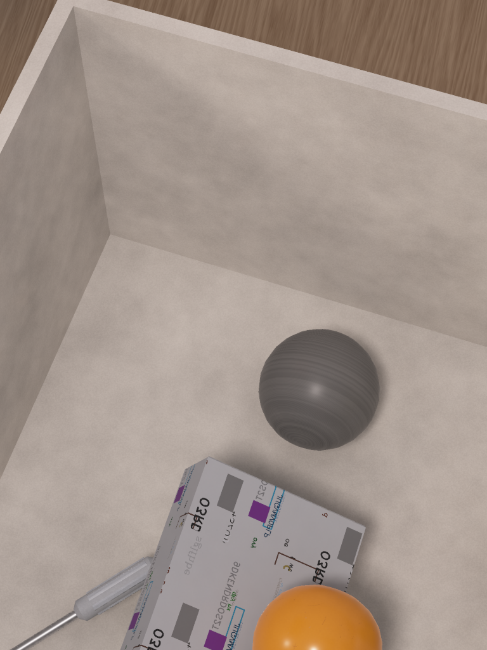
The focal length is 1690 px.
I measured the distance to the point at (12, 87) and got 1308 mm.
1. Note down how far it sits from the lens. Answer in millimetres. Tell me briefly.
Using the given value, 1308 mm.
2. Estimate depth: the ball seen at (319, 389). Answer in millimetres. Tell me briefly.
It's 1095 mm away.
